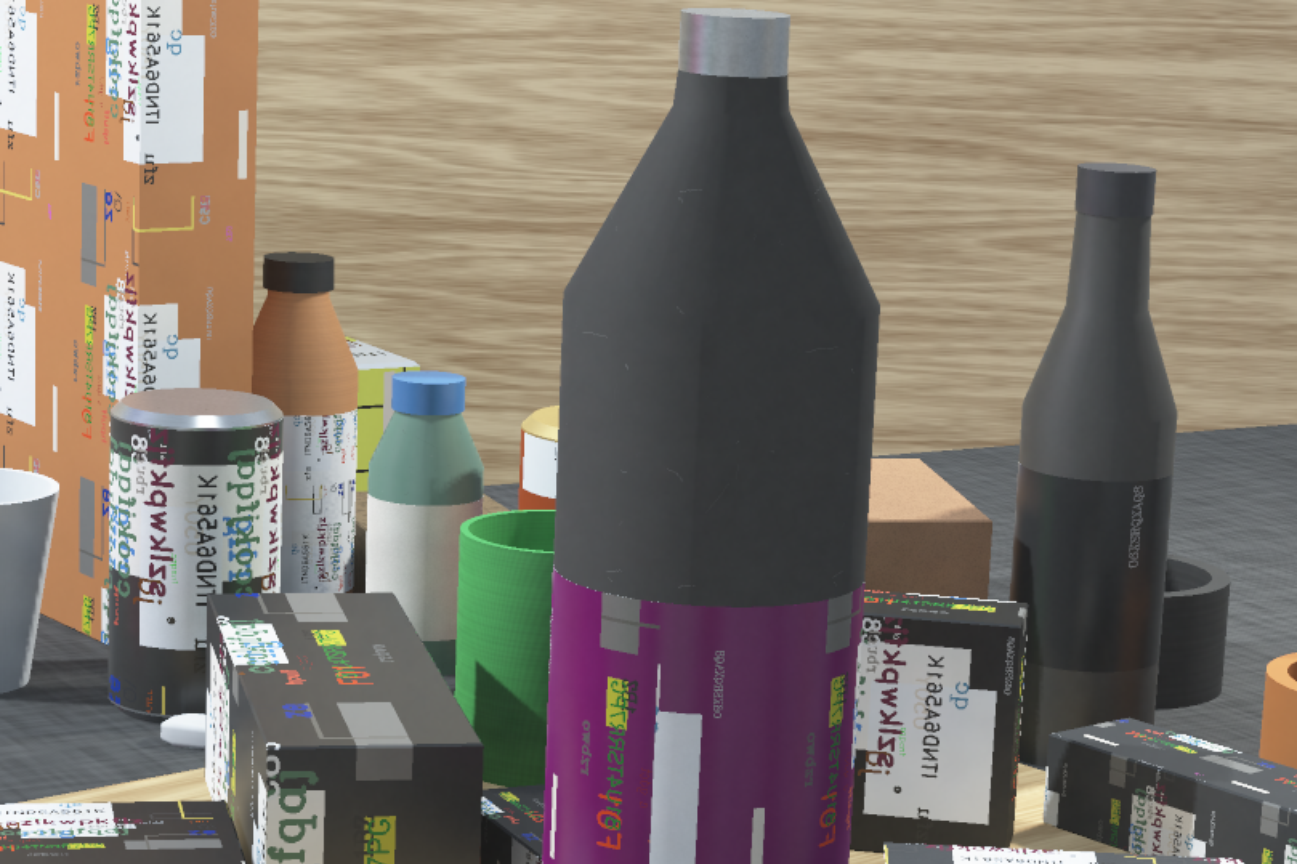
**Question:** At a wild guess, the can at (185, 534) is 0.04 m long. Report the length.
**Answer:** Around 0.13 m.

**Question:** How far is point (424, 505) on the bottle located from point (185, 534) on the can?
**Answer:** Around 0.13 m.

